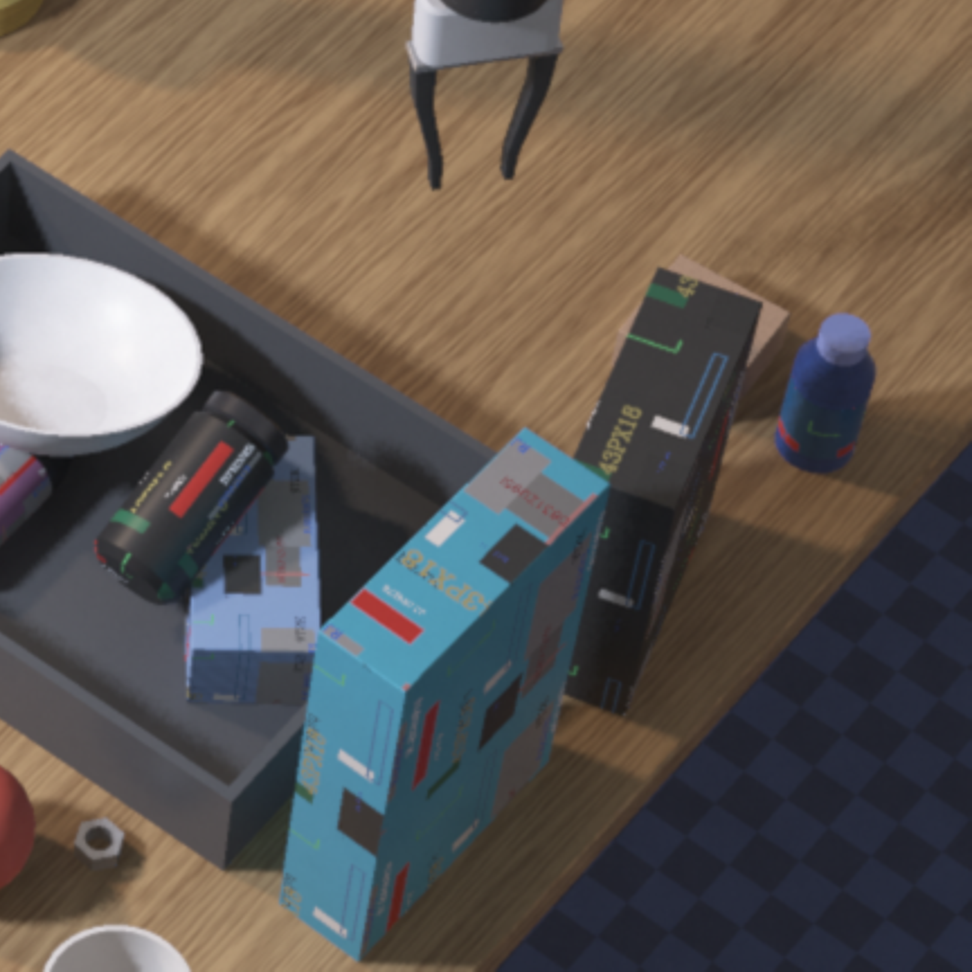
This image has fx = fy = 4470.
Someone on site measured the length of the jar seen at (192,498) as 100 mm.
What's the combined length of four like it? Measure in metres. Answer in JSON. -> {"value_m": 0.4}
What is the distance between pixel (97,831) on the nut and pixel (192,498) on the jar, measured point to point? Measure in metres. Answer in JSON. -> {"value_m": 0.16}
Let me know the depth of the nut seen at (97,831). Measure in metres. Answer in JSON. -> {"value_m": 1.99}
